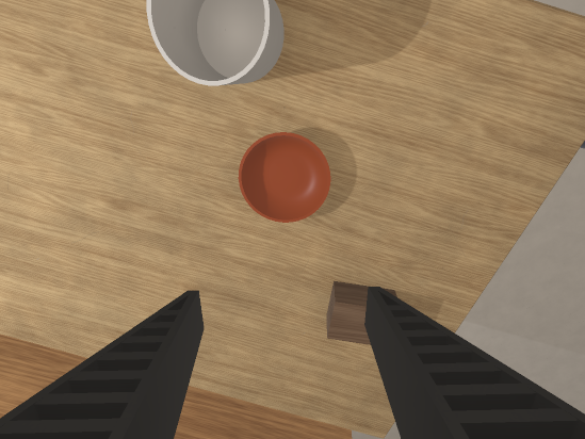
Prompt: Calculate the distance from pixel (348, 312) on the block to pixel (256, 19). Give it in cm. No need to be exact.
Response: ~30 centimetres.

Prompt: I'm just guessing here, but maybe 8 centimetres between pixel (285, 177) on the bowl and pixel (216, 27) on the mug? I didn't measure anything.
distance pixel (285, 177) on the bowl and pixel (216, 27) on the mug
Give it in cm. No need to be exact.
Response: ~15 centimetres.

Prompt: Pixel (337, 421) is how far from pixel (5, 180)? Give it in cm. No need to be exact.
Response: ~55 centimetres.

